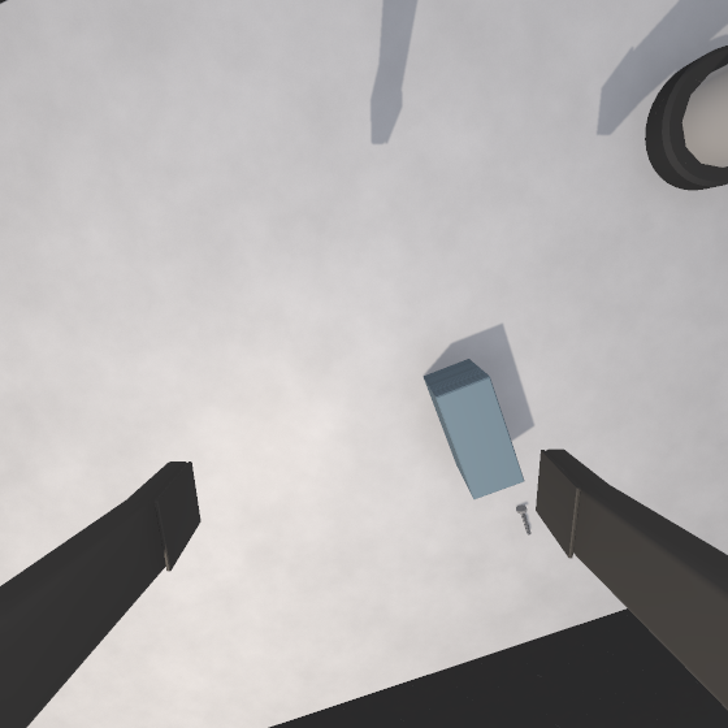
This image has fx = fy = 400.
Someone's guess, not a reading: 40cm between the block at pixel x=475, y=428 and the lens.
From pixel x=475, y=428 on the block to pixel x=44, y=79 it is 39.4cm.
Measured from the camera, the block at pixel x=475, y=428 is 29.7cm away.
